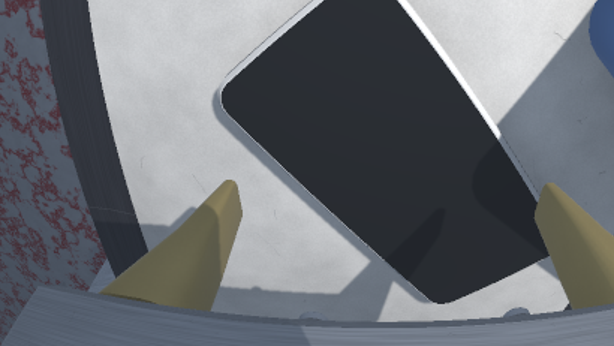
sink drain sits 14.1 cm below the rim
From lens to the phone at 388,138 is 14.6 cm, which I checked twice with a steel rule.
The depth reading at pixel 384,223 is 17.1 cm.
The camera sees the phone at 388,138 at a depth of 14.6 cm.
